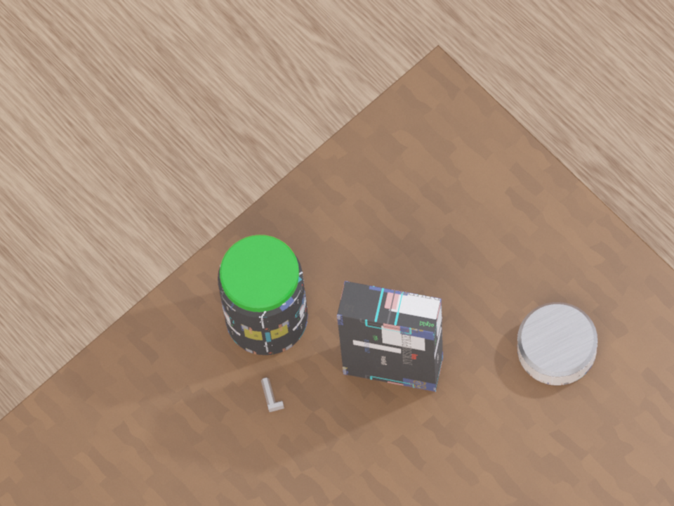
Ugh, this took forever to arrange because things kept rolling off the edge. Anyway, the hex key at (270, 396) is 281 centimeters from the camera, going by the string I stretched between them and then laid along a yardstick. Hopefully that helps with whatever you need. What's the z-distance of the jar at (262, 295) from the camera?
Depth: 273 centimeters.
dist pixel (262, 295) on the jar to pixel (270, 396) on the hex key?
Straight line: 11 centimeters.
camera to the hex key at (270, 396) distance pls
The depth is 281 centimeters.
